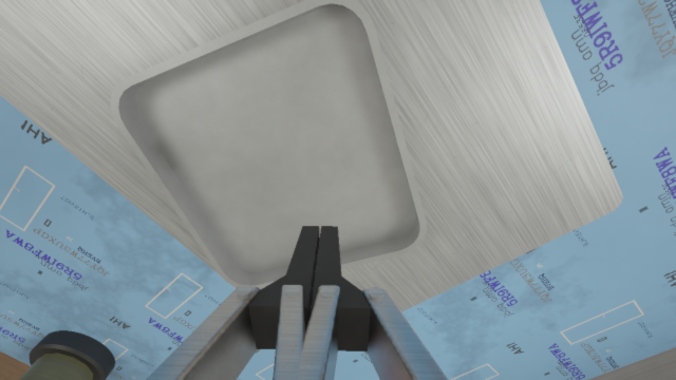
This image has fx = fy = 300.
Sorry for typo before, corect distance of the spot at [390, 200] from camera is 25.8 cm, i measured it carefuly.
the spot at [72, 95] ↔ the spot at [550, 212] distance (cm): 40.1
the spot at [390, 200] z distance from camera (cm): 25.8
